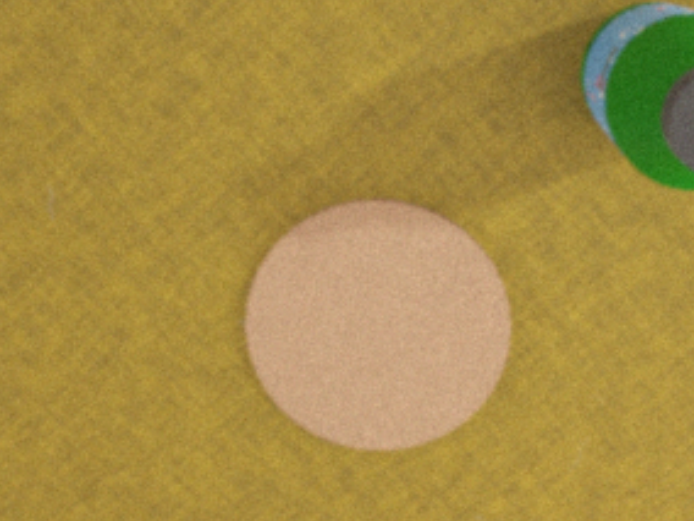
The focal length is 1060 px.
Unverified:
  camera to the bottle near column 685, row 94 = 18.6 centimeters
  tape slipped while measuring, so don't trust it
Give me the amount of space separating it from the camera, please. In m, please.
Approx. 0.264 metres.
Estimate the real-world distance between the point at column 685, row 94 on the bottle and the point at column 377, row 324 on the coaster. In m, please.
Approx. 0.183 metres.
